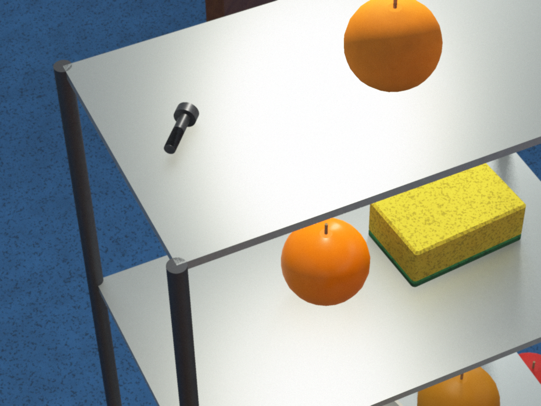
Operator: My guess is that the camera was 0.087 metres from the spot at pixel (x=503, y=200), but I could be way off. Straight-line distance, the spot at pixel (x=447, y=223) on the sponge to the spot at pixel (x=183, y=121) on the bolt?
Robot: 0.285 metres.
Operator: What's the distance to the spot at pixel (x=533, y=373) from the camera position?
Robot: 1.558 metres.
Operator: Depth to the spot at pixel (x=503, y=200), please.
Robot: 1.151 metres.
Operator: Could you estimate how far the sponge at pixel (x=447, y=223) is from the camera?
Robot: 1.134 metres.
